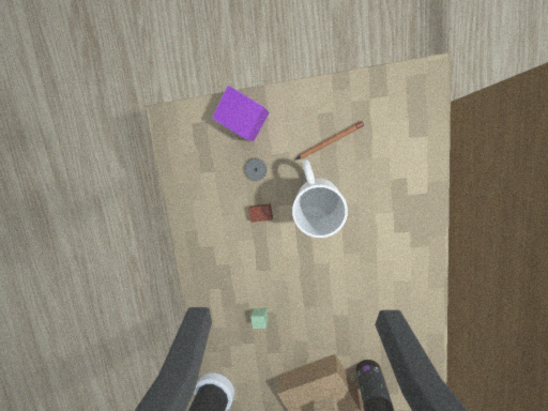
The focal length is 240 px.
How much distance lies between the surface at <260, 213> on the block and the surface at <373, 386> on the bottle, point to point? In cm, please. 36.5
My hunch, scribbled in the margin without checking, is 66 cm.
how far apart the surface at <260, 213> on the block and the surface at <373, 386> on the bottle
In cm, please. 36.5
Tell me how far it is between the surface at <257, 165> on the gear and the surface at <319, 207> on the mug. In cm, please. 13.5
